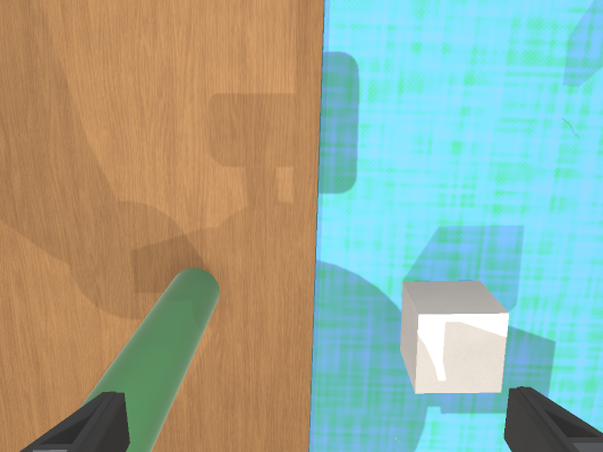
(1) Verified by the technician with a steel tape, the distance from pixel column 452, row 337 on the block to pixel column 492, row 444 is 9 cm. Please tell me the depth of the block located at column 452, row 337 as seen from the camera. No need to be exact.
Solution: approx. 19 cm
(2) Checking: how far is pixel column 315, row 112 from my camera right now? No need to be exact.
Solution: approx. 83 cm
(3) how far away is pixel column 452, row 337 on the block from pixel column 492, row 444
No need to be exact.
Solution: 9 cm
